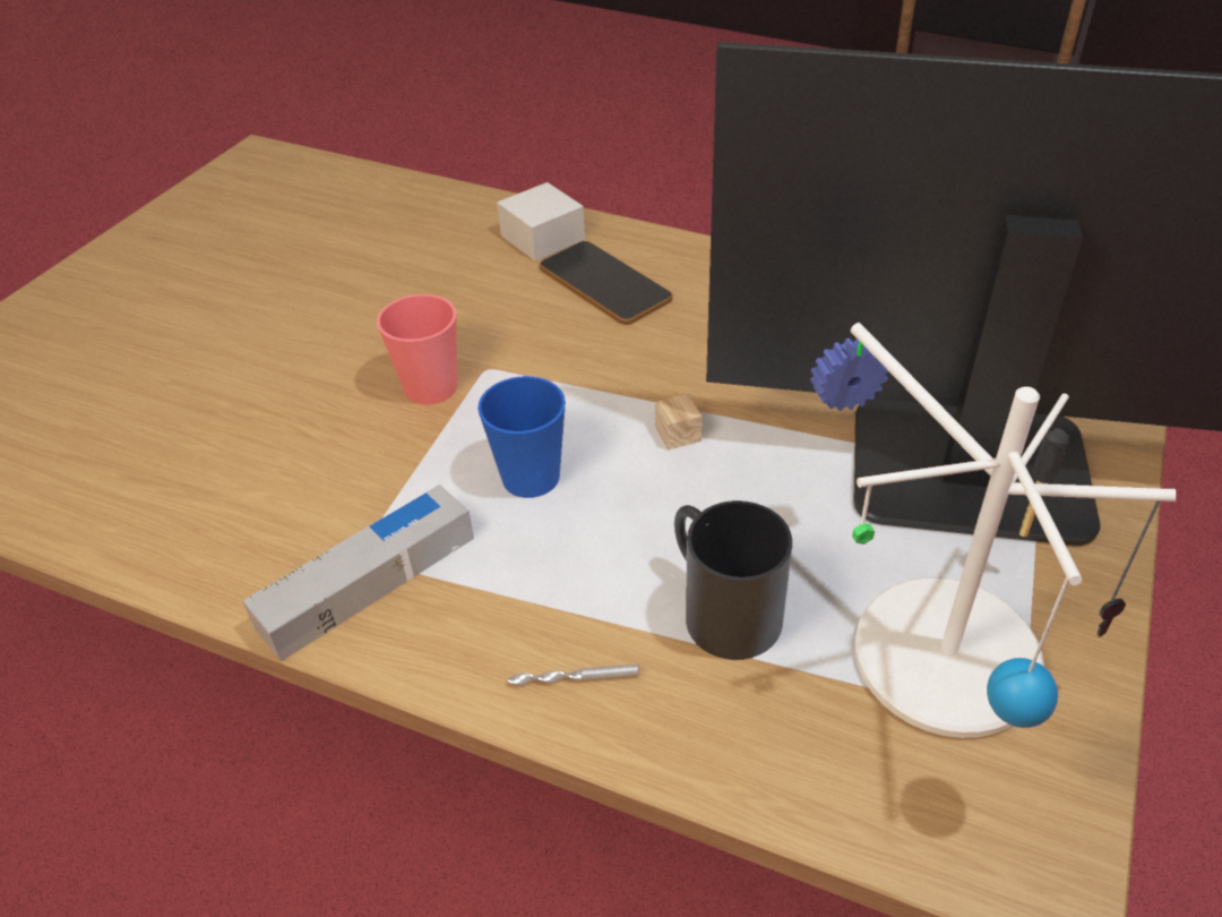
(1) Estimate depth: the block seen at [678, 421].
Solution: Seen from the camera, the block seen at [678, 421] lies at a depth of 99.4 centimeters.
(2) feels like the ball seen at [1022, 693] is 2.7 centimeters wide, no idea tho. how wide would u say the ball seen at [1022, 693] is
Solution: The true width of the ball seen at [1022, 693] is 4.1 centimeters.
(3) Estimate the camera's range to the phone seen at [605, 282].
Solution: The phone seen at [605, 282] sits 120.8 centimeters from the camera.
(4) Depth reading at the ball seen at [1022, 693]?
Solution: The camera sees the ball seen at [1022, 693] at a depth of 63.3 centimeters.
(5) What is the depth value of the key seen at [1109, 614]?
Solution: Measured from the camera, the key seen at [1109, 614] is 74.5 centimeters away.
